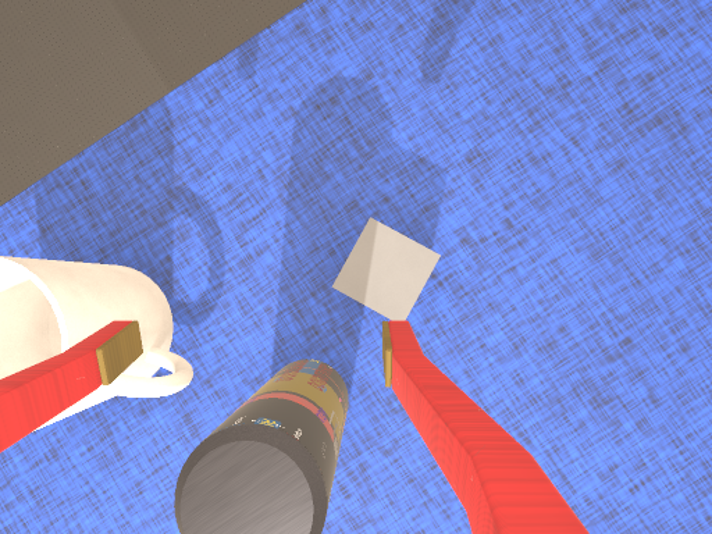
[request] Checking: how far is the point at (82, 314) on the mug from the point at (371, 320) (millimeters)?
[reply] 160mm
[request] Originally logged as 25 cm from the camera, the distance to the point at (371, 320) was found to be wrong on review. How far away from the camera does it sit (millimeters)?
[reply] 271mm
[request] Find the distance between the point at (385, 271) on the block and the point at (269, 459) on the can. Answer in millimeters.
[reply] 119mm
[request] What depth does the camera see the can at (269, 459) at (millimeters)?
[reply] 137mm
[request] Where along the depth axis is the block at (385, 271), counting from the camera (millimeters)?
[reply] 227mm
